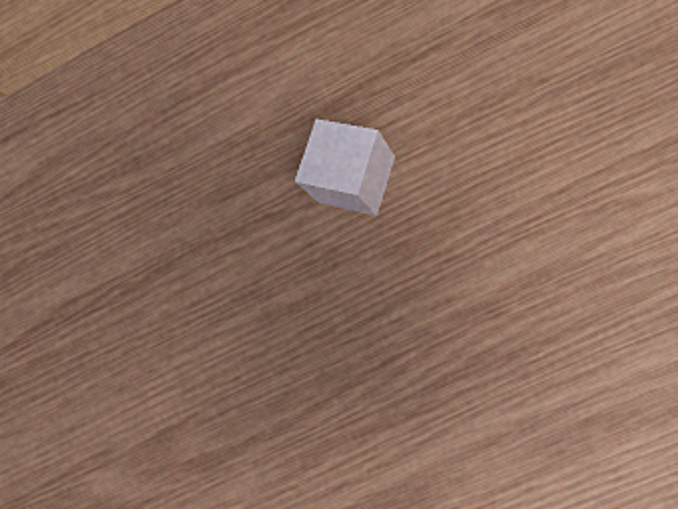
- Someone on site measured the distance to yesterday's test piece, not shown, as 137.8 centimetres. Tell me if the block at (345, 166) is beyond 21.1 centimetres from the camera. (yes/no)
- Yes
